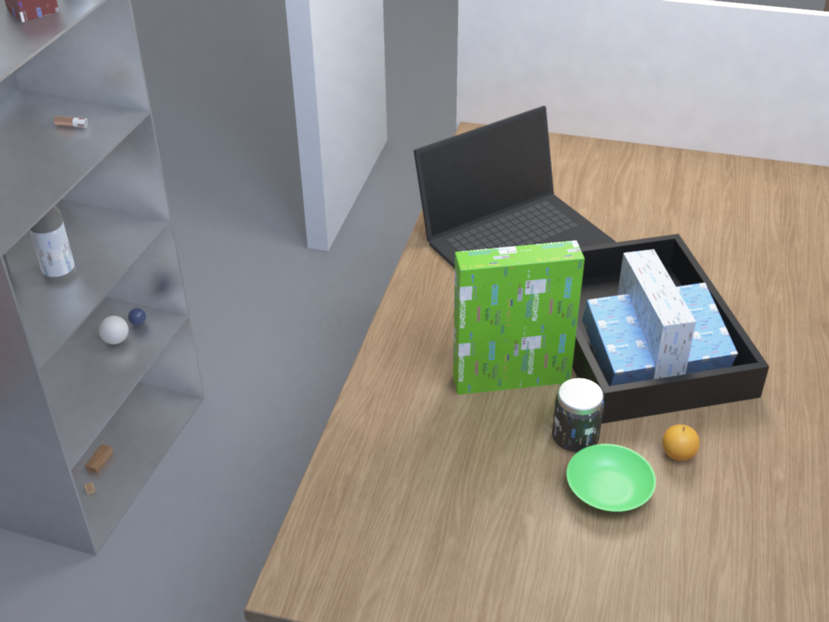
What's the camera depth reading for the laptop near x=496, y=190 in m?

roughly 2.3 m

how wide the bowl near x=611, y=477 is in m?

roughly 0.14 m

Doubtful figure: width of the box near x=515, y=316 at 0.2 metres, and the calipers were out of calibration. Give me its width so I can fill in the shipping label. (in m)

roughly 0.21 m

